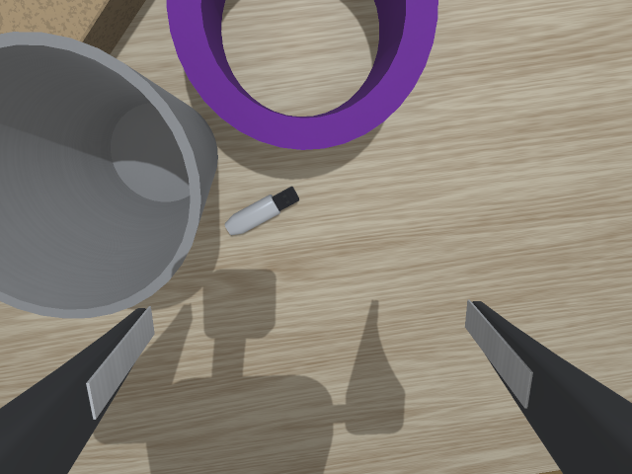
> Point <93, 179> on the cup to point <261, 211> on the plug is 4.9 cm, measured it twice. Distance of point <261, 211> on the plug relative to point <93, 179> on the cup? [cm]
4.9 cm
